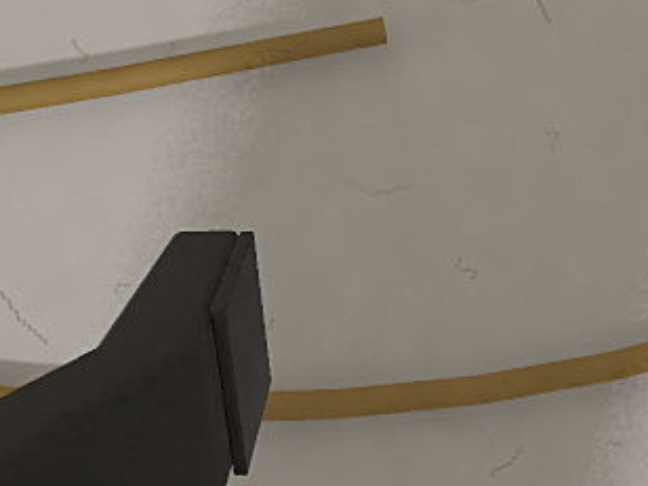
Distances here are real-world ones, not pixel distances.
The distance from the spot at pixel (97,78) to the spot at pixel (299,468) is 8 centimetres.
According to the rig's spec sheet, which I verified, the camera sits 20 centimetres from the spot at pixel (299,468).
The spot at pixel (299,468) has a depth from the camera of 20 centimetres.
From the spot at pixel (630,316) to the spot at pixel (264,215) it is 8 centimetres.
